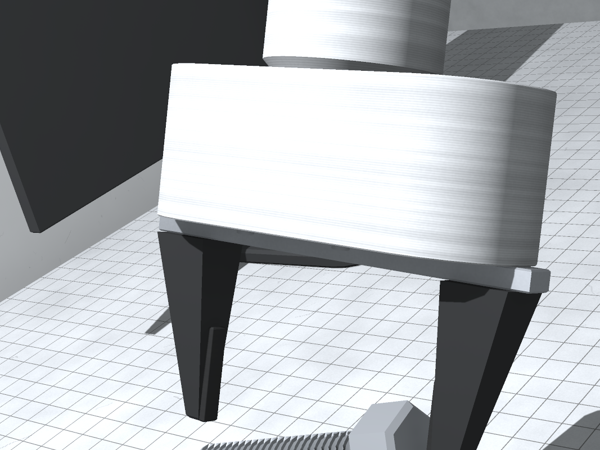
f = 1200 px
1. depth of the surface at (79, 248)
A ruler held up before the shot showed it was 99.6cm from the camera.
99.6cm
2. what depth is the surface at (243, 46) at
84.8cm
